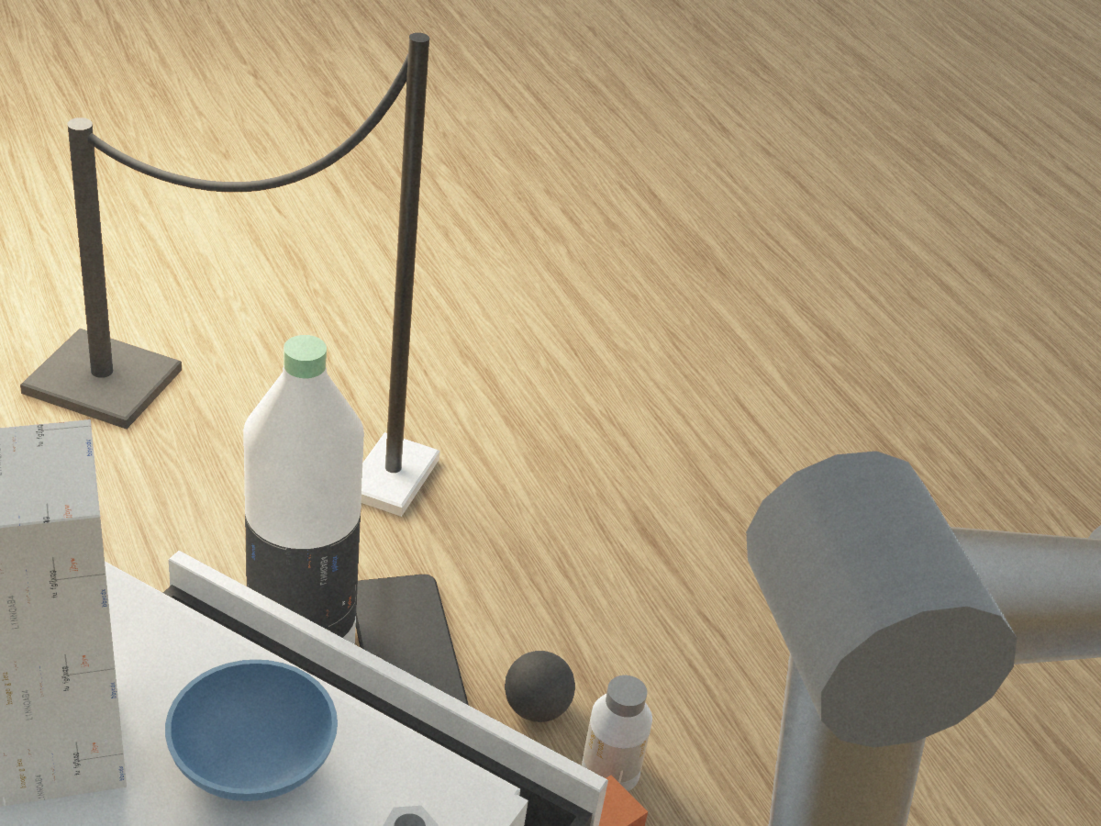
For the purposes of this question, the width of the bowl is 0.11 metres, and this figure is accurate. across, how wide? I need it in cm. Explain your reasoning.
Physical size ≈ 11.0 cm (as stated)
Answer: 11.0 cm
